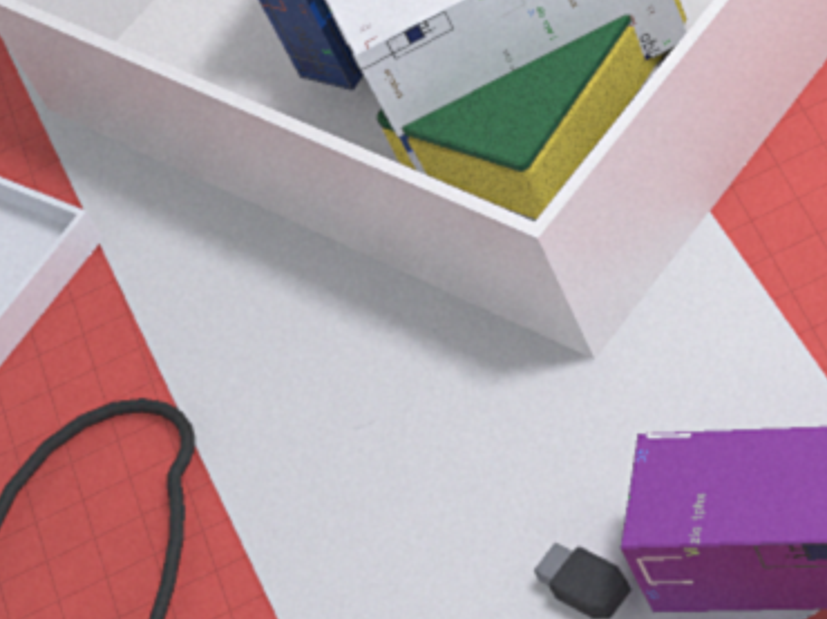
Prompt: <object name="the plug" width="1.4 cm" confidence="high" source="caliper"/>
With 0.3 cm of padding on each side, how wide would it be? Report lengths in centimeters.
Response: 2

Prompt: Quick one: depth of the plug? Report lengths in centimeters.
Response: 69.7

